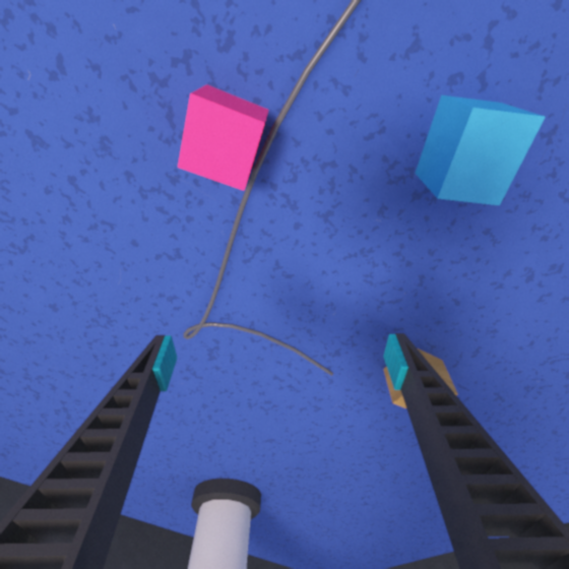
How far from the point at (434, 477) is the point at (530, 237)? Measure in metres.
About 0.196 meters
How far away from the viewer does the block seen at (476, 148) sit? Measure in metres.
About 0.149 meters
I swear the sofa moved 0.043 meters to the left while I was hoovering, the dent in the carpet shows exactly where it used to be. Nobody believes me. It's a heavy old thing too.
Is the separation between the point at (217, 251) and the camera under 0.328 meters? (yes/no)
Yes
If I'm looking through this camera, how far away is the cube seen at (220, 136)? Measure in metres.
About 0.152 meters
